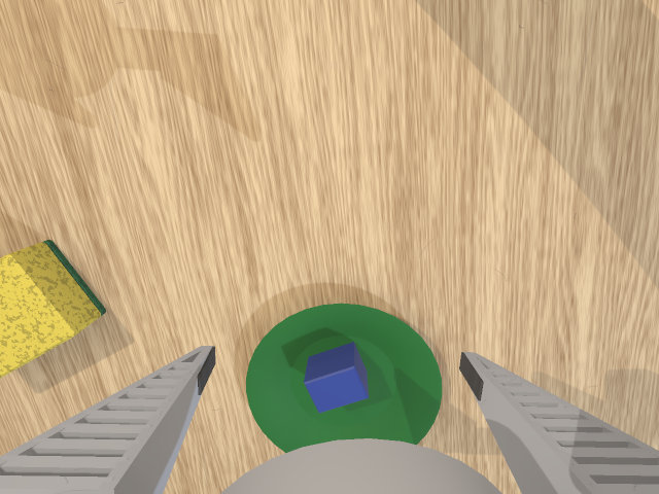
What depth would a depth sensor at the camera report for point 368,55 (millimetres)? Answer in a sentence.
The camera is 254 mm from point 368,55.
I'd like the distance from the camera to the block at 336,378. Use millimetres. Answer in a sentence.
That's 279 mm.
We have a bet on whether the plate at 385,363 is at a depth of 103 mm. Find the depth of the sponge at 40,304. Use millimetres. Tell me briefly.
Maybe 272 mm.
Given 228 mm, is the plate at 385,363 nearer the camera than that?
no
